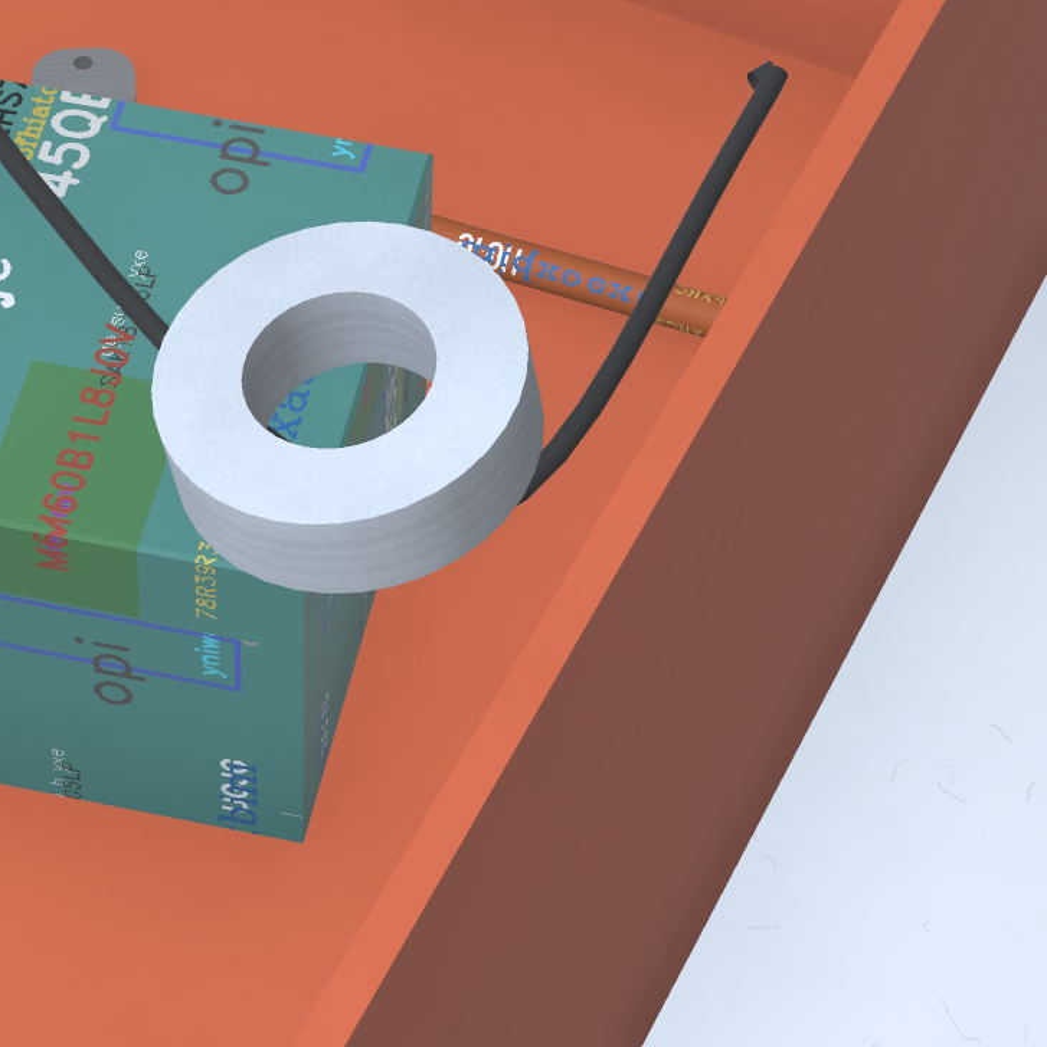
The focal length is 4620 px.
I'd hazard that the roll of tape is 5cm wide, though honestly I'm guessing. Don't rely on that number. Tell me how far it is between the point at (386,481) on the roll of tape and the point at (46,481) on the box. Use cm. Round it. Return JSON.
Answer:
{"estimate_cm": 8}
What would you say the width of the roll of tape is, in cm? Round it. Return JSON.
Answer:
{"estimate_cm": 6}
